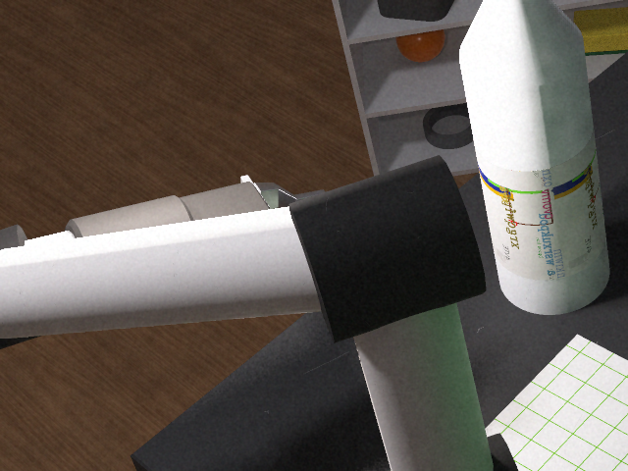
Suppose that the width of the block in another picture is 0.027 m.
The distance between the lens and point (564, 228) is 1.278 m.
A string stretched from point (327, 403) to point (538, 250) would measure 0.2 m.
